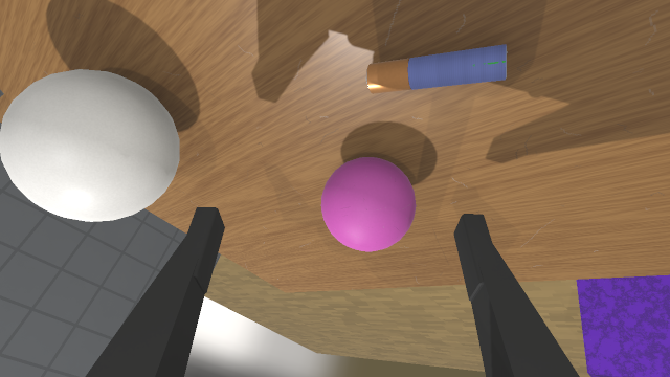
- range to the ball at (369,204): 0.145m.
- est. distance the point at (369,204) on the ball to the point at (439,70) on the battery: 0.056m.
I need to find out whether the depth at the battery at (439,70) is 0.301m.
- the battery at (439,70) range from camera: 0.116m.
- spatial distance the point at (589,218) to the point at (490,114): 0.079m.
